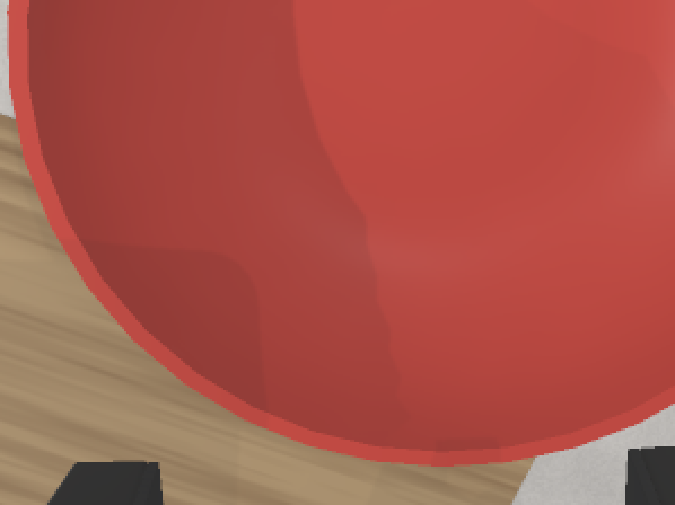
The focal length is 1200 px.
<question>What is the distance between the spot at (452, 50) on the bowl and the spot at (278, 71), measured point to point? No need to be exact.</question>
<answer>3cm.</answer>
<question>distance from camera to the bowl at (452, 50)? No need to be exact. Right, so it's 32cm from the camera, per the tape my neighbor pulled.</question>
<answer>32cm.</answer>
